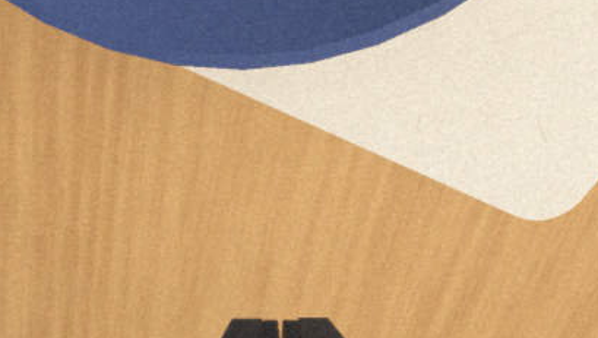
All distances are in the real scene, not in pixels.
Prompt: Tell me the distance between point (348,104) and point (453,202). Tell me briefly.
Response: About 1.7 inches apart.

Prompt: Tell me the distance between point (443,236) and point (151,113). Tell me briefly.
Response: Somewhere around 3.4 inches.

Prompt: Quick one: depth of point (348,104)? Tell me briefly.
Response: 6 inches from the camera.

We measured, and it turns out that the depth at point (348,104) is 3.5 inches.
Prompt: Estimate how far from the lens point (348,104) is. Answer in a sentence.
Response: The depth is 3.5 inches.

